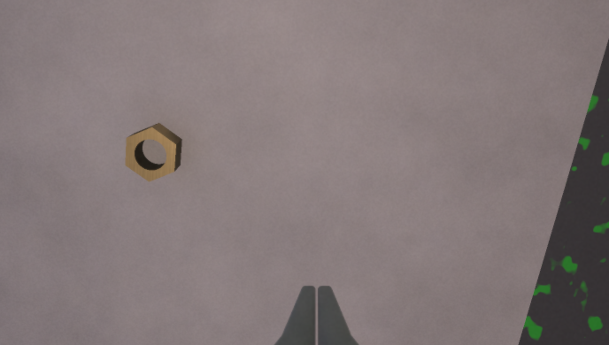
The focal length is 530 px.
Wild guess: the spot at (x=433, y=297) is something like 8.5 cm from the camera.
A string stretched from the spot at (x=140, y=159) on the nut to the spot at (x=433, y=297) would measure 13.9 cm.
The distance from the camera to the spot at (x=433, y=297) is 23.5 cm.
